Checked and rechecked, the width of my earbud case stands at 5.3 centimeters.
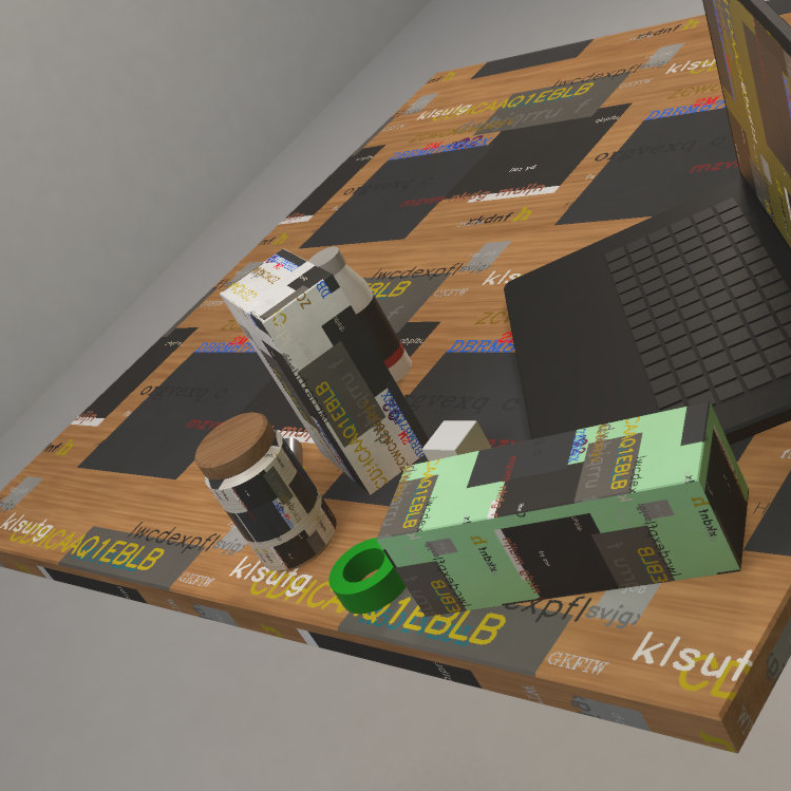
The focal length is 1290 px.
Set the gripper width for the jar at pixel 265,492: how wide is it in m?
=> Approx. 0.062 m.
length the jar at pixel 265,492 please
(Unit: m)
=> Approx. 0.117 m.
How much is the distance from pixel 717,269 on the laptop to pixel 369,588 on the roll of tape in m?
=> Approx. 0.363 m.
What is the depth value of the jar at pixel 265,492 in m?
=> Approx. 0.899 m.
